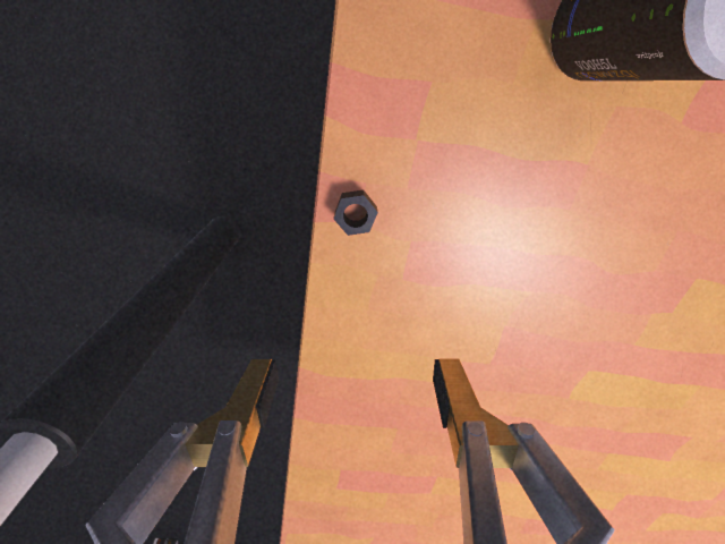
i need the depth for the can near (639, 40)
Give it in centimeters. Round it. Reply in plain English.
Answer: Somewhere near 17cm.
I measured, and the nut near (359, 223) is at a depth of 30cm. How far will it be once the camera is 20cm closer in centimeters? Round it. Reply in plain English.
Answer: That comes to 10cm.
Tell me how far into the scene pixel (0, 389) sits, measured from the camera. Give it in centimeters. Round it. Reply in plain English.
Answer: The depth is 129cm.
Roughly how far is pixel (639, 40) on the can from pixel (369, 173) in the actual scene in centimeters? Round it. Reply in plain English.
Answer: It comes to 18cm.
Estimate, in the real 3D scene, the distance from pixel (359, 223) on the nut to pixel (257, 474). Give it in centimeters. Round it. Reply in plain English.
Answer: Straight line: 163cm.
